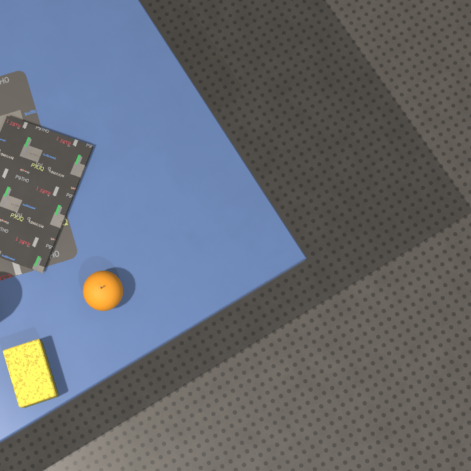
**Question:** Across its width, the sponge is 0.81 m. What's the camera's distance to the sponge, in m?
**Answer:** I'd say 1.49 m.

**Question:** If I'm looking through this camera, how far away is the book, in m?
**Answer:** About 1.58 m.

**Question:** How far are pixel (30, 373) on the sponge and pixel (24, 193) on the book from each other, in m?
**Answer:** It's about 0.3 m.

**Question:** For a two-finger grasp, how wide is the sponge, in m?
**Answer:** About 0.06 m, going by the photo. Is 0.81 m a typo?

